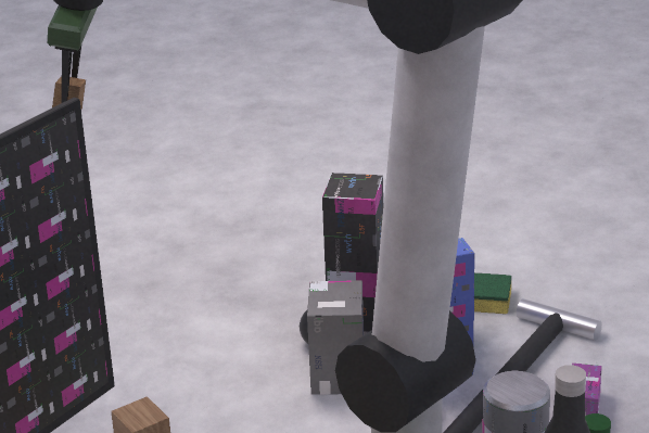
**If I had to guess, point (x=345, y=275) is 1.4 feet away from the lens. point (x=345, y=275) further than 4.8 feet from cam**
Yes.

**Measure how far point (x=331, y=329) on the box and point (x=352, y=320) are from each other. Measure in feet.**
Estimated: 0.1 feet.

